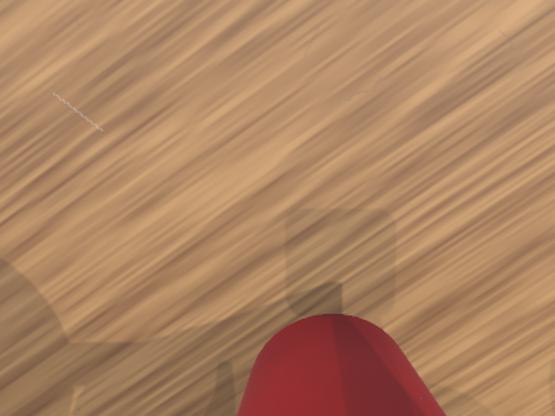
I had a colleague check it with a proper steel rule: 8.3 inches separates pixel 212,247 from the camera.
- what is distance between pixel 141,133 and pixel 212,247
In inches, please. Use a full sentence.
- The vector from pixel 141,133 to pixel 212,247 has a length of 1.5 inches.
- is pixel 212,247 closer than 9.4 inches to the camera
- Yes
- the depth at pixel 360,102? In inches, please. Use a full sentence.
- The distance from the camera to pixel 360,102 is 7.9 inches.
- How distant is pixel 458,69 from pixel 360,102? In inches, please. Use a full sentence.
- As the crow flies, pixel 360,102 to pixel 458,69 is 1.1 inches.
